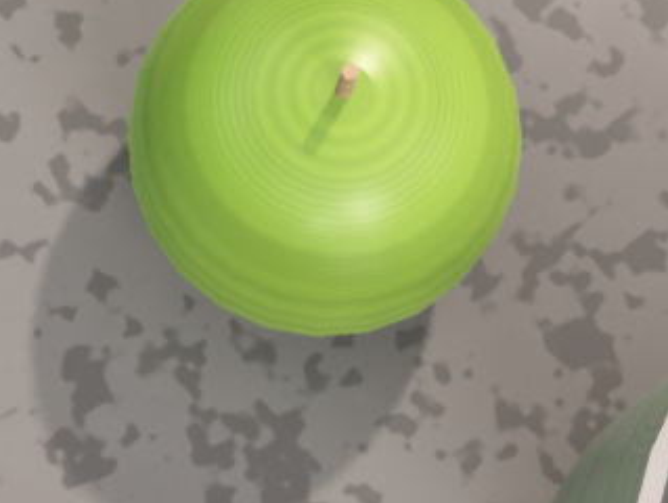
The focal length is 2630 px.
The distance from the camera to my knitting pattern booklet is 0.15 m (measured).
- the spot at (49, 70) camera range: 0.44 m.
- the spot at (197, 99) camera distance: 0.389 m.
